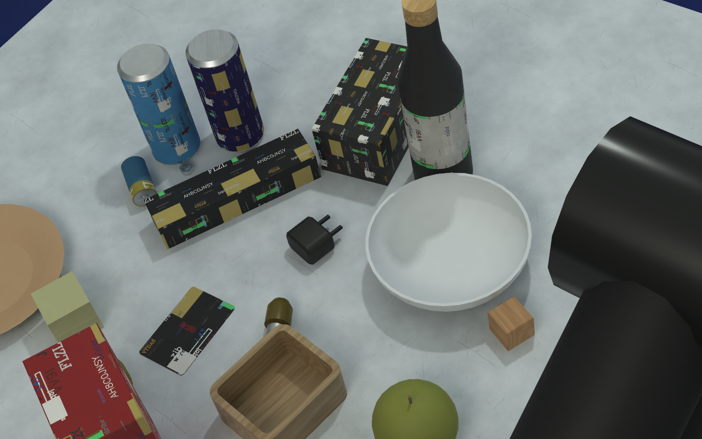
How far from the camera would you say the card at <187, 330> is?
117.5 centimetres
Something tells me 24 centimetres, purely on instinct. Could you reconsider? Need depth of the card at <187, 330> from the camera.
117.5 centimetres
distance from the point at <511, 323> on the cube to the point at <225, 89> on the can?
37.3 centimetres
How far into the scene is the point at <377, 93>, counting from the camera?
124.1 centimetres
